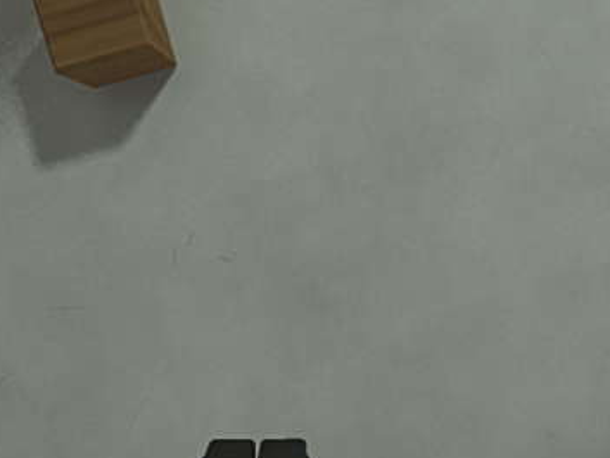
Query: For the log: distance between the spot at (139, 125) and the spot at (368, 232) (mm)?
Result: 72 mm or so.
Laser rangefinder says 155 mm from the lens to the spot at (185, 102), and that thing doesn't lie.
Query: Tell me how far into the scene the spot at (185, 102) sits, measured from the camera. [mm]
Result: The stated value is 155 mm.
